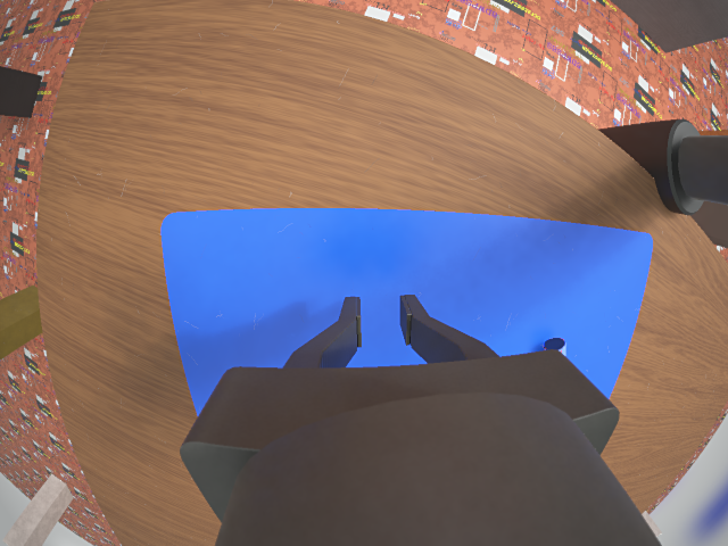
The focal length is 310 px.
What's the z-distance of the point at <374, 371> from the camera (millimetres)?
69

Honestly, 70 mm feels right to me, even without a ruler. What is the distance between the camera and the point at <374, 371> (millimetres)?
69

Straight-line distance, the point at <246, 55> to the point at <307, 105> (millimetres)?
56

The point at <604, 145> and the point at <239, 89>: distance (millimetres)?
261

